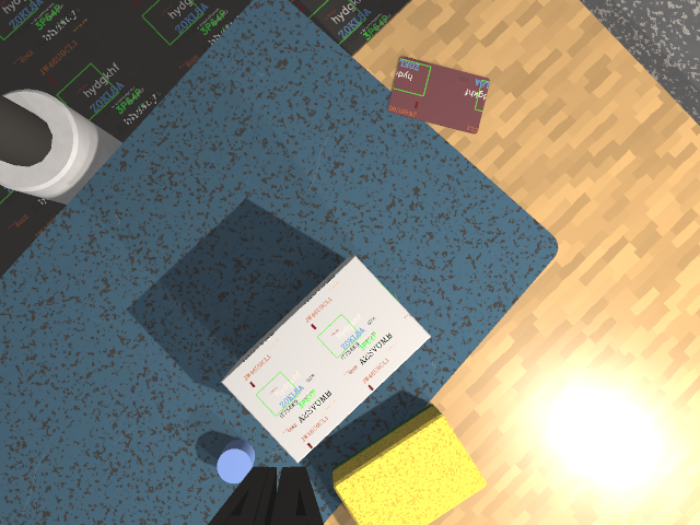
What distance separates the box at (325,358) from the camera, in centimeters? Somewhere near 36.4 centimeters.
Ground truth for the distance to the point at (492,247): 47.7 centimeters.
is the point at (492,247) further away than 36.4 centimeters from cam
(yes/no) yes
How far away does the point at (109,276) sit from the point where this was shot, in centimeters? That's 45.1 centimeters.
